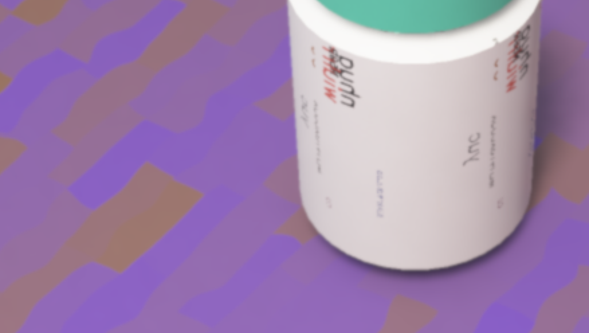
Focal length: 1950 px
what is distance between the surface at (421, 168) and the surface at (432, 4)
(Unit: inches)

~2 in

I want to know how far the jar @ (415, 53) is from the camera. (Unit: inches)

~17 in

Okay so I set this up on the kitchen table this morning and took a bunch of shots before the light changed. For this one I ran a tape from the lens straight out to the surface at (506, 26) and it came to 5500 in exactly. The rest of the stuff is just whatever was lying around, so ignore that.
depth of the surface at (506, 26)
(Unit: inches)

About 18 in, going by the photo. Is 5500 in a typo?

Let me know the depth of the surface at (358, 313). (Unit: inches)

~19 in

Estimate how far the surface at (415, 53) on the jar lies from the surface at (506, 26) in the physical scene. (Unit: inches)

~1 in

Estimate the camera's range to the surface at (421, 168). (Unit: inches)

~18 in

